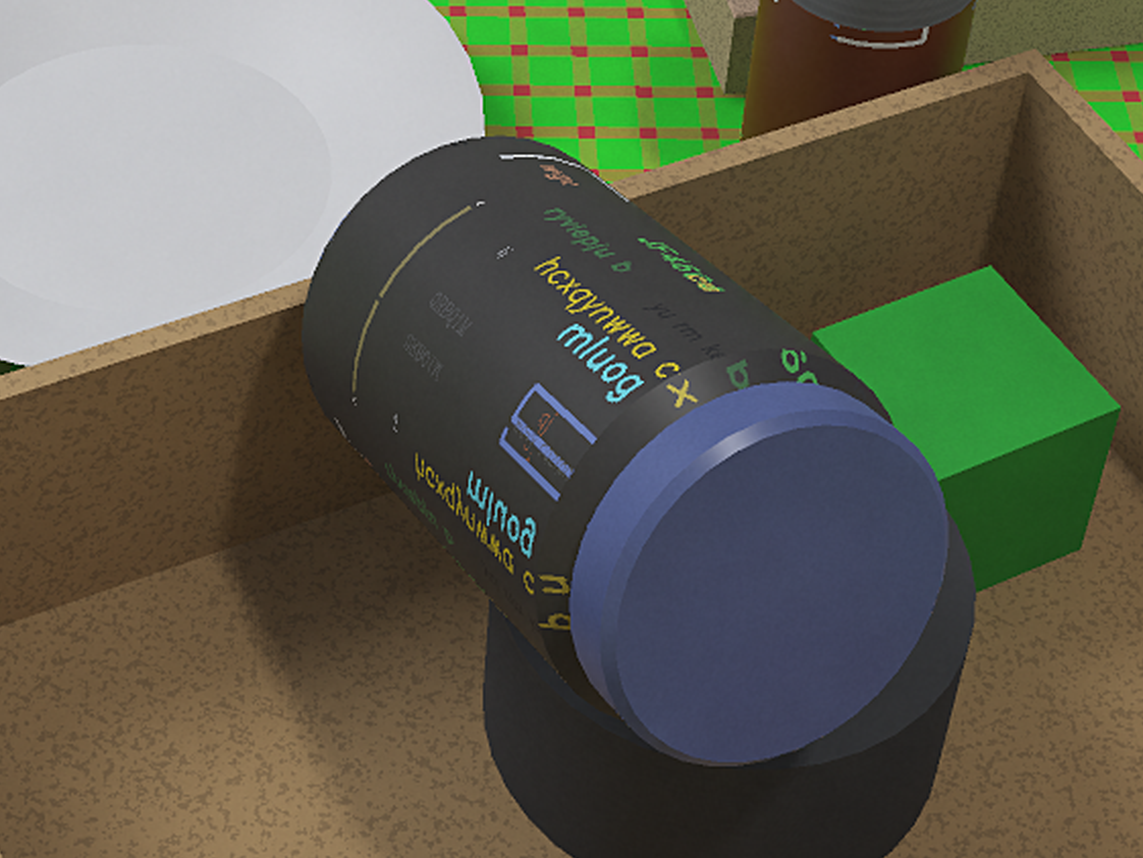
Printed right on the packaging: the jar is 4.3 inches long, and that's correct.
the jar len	4.3 inches.
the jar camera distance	15.3 inches.
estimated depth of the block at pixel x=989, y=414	19.3 inches.
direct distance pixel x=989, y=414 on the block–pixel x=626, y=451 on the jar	4.9 inches.
